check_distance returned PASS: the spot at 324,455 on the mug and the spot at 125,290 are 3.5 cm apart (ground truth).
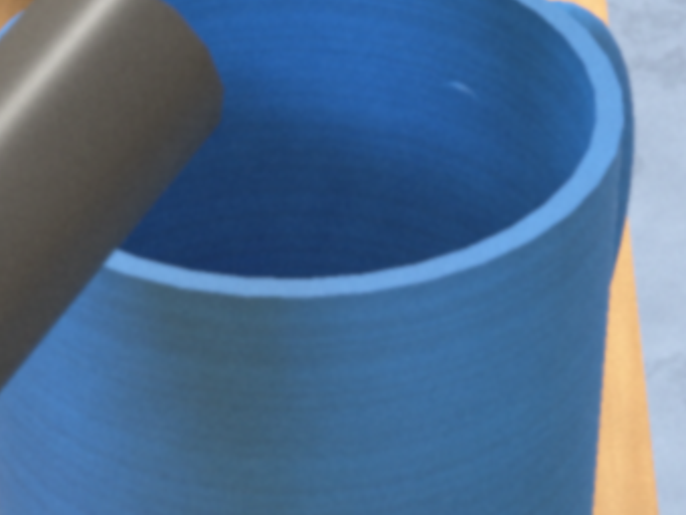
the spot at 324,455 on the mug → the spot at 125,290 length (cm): 3.5
